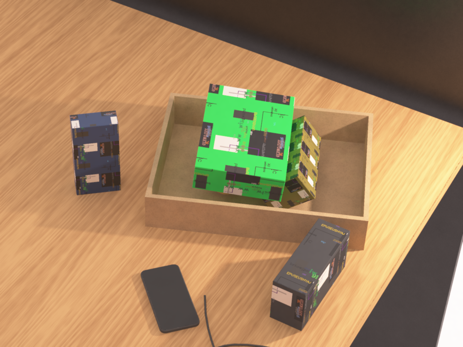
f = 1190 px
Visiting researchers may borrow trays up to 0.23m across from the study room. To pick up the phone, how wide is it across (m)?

0.07m

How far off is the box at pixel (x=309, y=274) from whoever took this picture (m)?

1.98m

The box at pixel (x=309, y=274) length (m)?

0.2m

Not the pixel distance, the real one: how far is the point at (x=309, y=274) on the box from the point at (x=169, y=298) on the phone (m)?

0.25m

